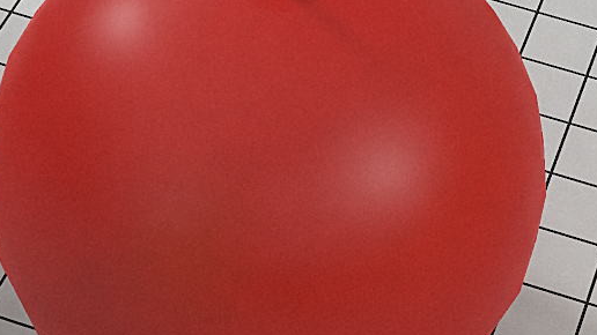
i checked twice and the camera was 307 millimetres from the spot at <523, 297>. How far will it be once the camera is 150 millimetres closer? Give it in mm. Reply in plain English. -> Going by the figure you gave, it's 157 millimetres.
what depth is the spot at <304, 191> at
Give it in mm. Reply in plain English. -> Relative to the camera, the spot at <304, 191> sits at a depth of 238 millimetres.
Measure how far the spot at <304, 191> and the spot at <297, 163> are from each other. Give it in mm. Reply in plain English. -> As the crow flies, the spot at <304, 191> to the spot at <297, 163> is 3 millimetres.
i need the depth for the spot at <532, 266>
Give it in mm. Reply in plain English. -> The range from the camera to the spot at <532, 266> is 311 millimetres.
